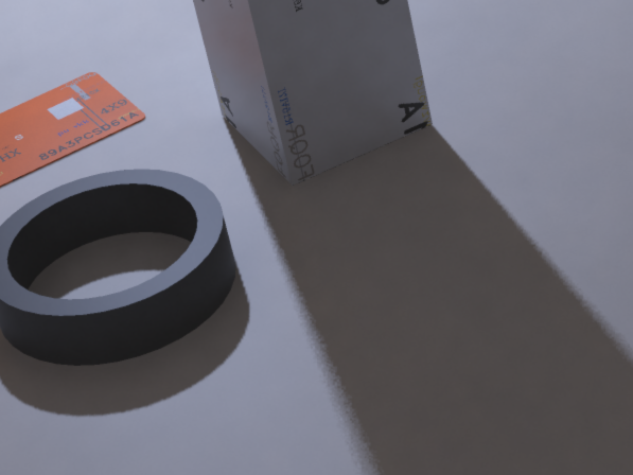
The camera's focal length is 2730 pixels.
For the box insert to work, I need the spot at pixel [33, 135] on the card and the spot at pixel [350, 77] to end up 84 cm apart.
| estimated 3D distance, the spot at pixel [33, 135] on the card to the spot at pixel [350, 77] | 16 cm. |
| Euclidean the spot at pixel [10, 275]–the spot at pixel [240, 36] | 13 cm. |
